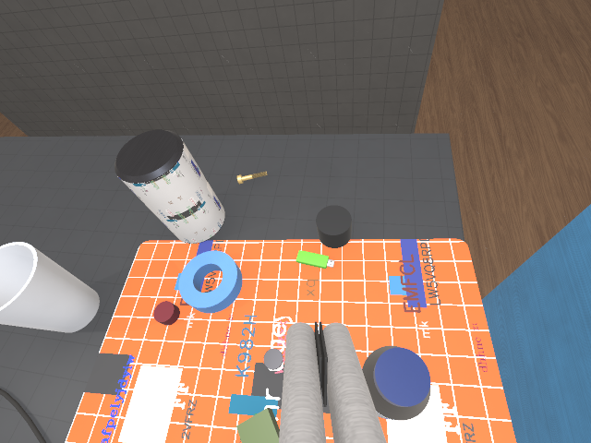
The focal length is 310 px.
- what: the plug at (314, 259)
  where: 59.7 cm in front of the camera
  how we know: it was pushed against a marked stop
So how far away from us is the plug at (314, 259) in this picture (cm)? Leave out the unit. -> 59.7
